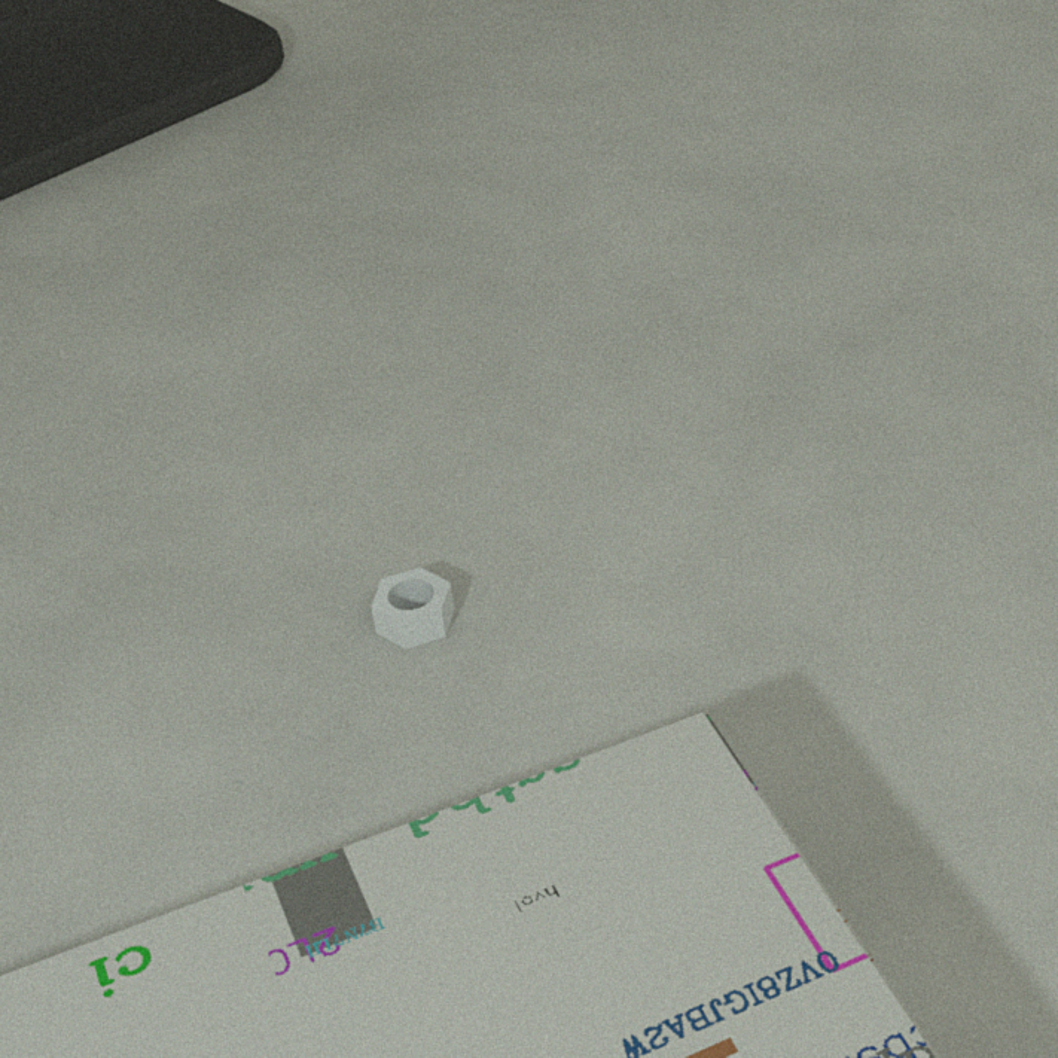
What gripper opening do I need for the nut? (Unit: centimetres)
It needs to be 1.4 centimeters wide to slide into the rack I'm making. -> 1.8 centimeters
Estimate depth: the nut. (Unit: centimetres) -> 43.1 centimeters
